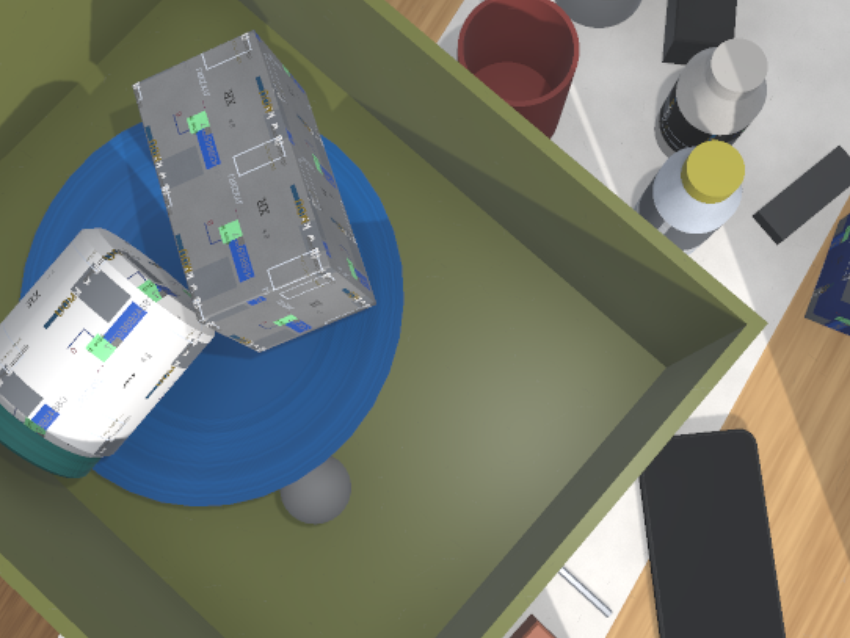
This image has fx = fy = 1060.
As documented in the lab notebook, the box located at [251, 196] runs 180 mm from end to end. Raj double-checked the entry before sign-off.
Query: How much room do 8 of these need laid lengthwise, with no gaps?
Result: 1440 mm
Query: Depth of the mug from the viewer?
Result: 757 mm
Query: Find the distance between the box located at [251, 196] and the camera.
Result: 608 mm
